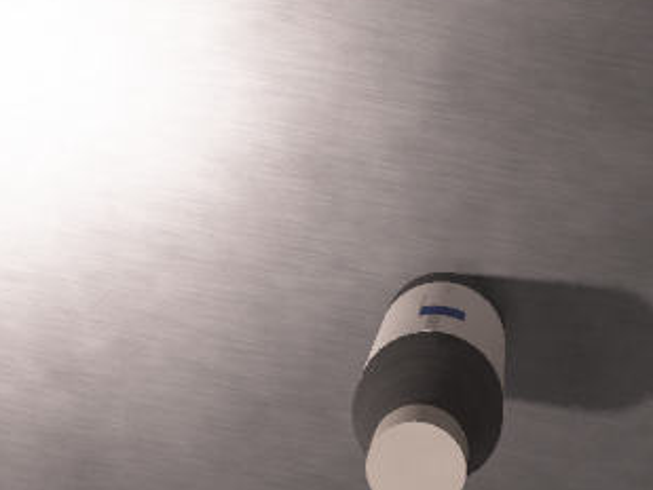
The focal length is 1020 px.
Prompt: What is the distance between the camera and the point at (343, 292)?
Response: 432 millimetres

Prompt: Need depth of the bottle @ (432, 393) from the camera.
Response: 322 millimetres

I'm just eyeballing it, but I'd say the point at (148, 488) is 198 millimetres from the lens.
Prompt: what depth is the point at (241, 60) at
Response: 416 millimetres

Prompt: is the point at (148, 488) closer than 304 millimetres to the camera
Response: no

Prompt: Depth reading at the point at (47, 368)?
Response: 464 millimetres

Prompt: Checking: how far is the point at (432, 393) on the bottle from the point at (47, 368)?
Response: 208 millimetres

